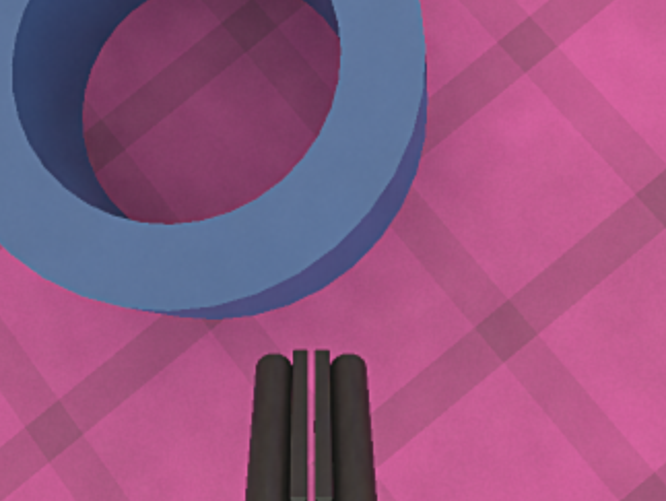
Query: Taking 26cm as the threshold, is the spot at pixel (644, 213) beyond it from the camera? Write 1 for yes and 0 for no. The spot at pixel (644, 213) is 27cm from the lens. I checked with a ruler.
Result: 1
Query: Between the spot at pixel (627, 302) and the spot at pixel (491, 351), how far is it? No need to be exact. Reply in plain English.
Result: Straight line: 4cm.
